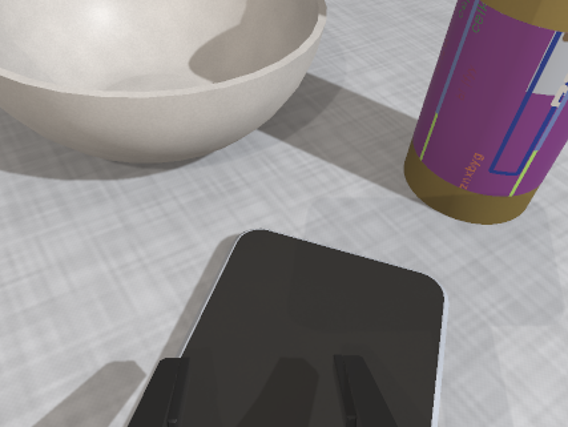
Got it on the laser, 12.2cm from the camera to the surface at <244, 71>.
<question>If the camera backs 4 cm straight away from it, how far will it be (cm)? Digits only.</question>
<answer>16.2</answer>
